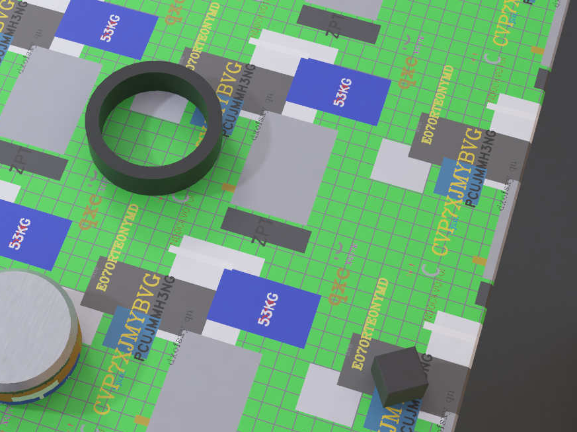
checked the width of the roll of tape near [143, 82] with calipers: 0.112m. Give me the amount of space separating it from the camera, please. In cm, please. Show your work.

Real size ≈ 11.2 cm (as stated)
Edge pixels: (85, 128), (222, 128)
Size in pixels = 222 - 85 = 137 px
Focal length ≈ 1240 px
Distance = focal length · real size / size in pixels = 1240 · 11.2 / 137 = 101.4 cm
